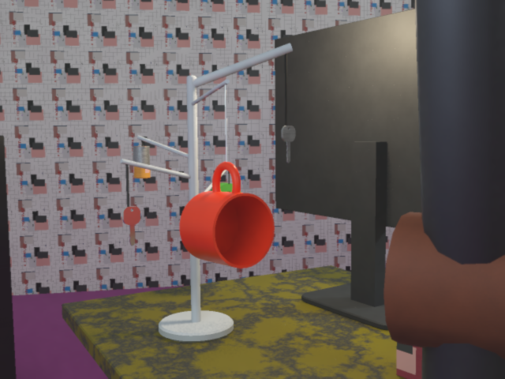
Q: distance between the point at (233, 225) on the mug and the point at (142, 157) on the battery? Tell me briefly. approx 23.6 cm
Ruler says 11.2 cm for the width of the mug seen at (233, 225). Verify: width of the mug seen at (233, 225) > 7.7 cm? yes
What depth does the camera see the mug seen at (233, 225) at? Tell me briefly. The depth is 76.9 cm.
